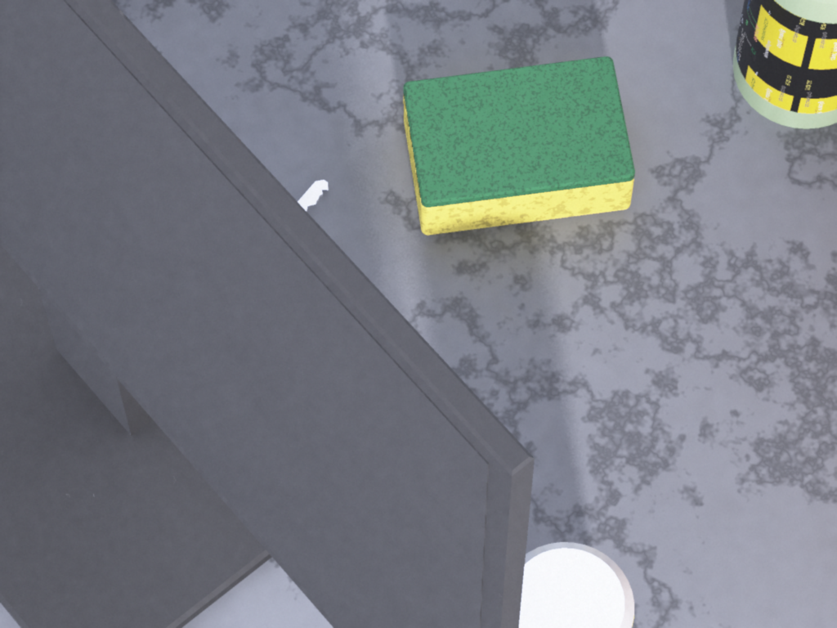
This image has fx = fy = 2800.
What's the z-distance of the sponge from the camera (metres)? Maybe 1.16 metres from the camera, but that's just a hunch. About 1.28 metres.
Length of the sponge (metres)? 0.1 metres or so.
